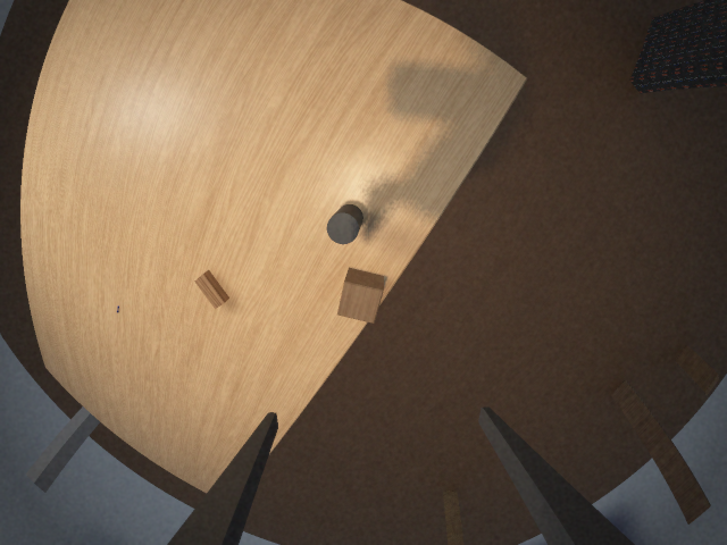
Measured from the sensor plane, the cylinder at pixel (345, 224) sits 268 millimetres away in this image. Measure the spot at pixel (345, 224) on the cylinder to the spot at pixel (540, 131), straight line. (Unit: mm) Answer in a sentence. It comes to 1055 millimeters.
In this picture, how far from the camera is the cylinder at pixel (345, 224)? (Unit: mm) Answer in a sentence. The depth is 268 millimeters.
